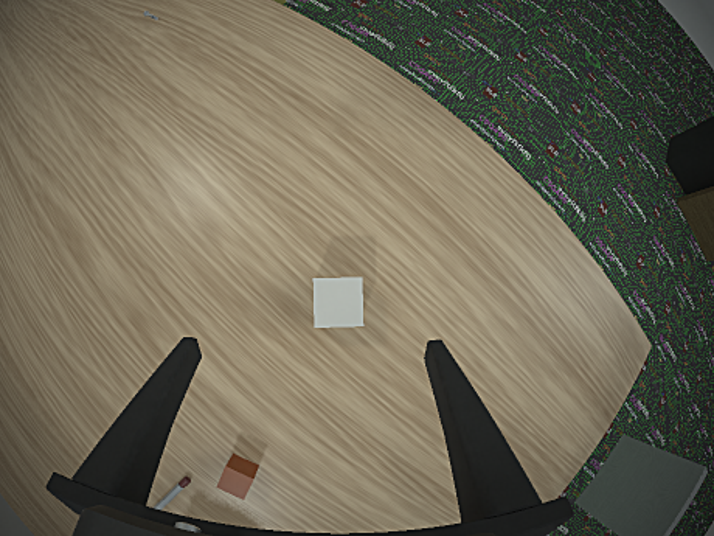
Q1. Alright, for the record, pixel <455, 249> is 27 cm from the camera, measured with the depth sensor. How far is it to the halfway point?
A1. Going by the figure you gave, it's 13.5 cm.

